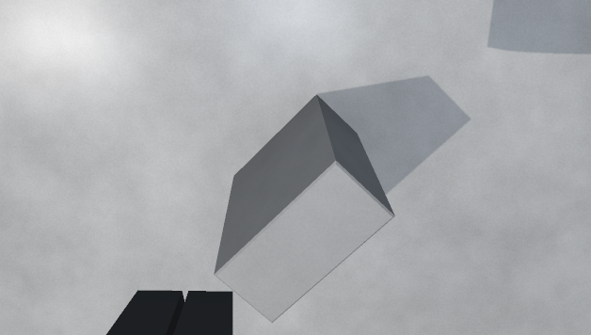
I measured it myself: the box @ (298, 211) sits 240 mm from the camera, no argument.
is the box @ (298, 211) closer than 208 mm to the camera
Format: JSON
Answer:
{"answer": false}
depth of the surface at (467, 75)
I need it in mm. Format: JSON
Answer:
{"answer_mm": 347}
